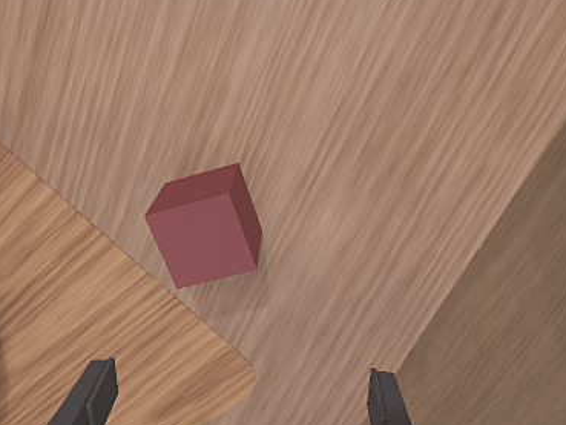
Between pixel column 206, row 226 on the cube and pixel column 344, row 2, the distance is 85 mm.
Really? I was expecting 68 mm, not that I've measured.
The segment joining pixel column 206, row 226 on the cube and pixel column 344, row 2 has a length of 85 mm.
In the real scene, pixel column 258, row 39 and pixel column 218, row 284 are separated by 98 mm, point to point.
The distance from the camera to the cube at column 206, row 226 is 171 mm.
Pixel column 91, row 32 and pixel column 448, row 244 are 151 mm apart.
